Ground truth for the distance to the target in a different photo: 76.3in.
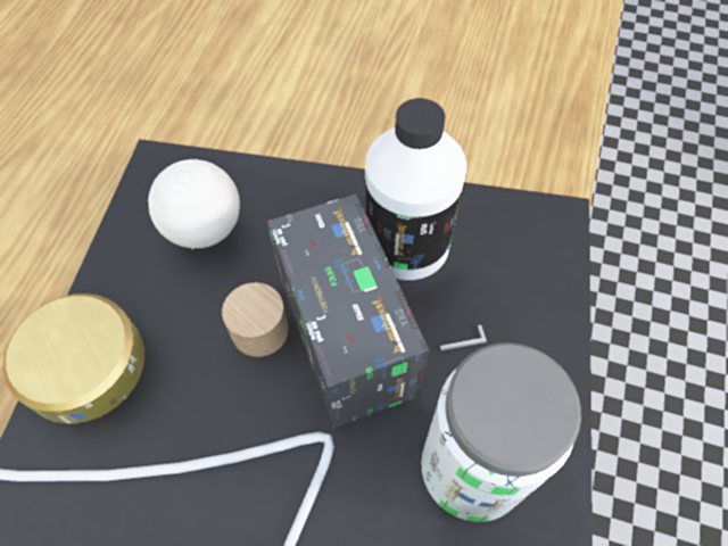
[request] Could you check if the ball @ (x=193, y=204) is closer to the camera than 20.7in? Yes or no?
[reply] Yes.
